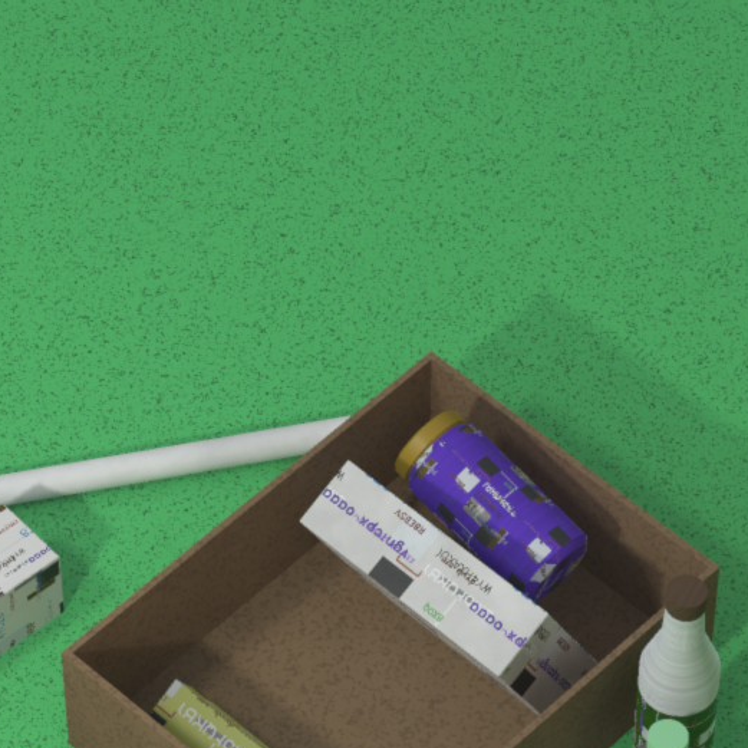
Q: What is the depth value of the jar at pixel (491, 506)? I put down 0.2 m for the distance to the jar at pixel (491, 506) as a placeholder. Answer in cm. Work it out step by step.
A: Real size: about 15.7 cm
Edges: (417, 432), (563, 578)
Apparent size = sqrt((563 - 417)^2 + (578 - 432)^2) = 206 px
Focal length: about 4930 px
Distance from the camera = focal length * real size / apparent size = 4930 * 15.7 / 206 = 375.7 cm
